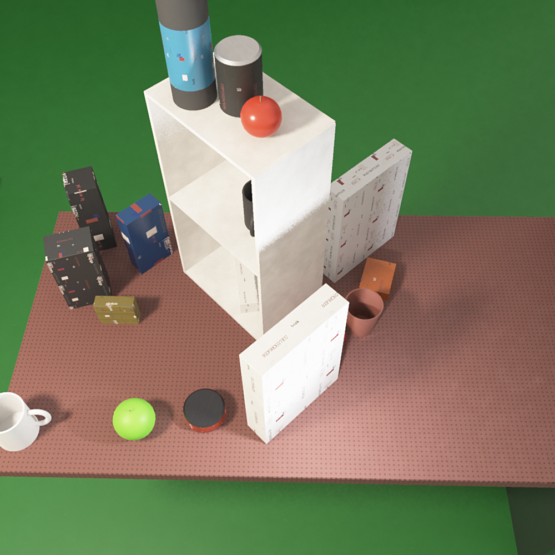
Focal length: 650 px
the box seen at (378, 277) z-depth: 149 cm
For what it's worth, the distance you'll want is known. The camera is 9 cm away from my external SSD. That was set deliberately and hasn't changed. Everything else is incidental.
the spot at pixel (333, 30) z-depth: 336 cm
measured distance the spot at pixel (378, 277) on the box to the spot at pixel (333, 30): 227 cm
